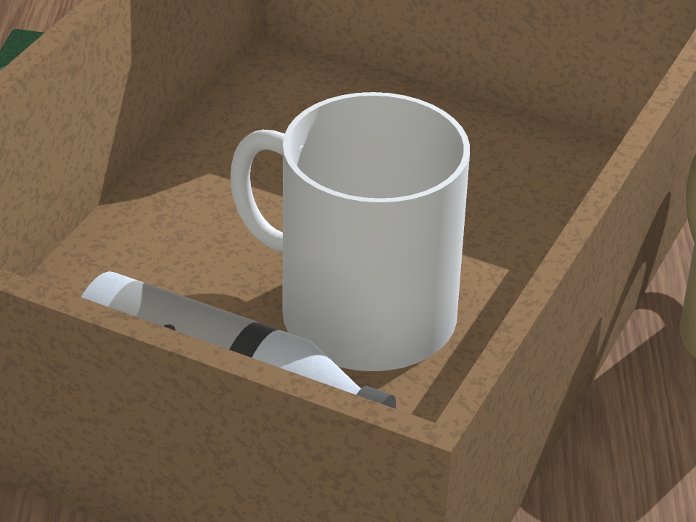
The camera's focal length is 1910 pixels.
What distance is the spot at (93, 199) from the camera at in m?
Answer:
1.032 metres
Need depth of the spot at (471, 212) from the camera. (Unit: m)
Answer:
1.042 metres
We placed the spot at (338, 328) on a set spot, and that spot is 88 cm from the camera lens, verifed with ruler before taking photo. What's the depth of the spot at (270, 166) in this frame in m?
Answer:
1.015 metres
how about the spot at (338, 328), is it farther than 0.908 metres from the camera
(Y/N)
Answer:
N
